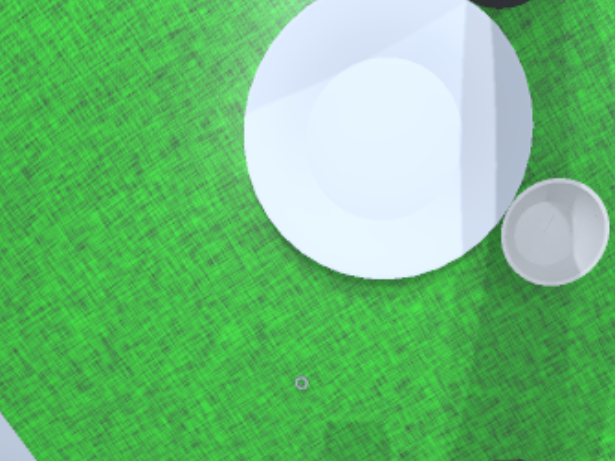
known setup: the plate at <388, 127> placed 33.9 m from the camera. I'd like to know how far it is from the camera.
Roughly 33.9 cm. The 33.9 m figure must have the wrong number or unit.
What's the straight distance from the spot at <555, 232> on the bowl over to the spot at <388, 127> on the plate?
~14.8 cm
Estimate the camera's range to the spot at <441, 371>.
~33.1 cm
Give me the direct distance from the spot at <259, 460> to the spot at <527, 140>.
~31.8 cm
